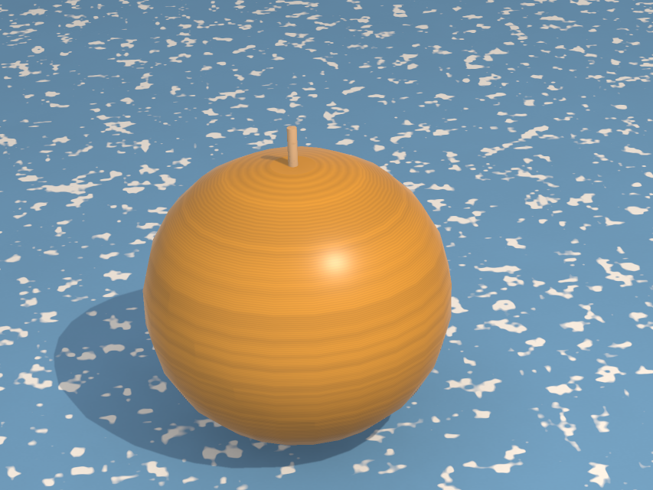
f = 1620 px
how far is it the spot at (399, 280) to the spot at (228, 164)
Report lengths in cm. 5.7 cm.
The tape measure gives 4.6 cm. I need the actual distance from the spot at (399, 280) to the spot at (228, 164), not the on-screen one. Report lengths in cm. 4.6 cm.
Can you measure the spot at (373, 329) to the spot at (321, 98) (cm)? 21.5 cm.
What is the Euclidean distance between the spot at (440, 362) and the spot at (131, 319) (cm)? 7.8 cm.
